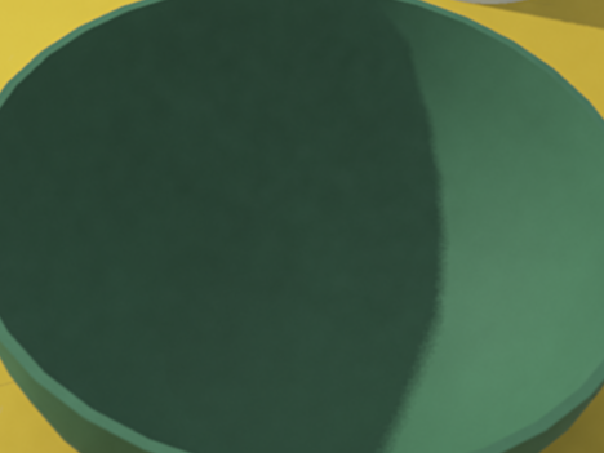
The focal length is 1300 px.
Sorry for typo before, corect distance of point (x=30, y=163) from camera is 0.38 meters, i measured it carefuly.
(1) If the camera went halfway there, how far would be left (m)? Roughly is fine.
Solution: Going by the figure you gave, it's 0.19 meters.
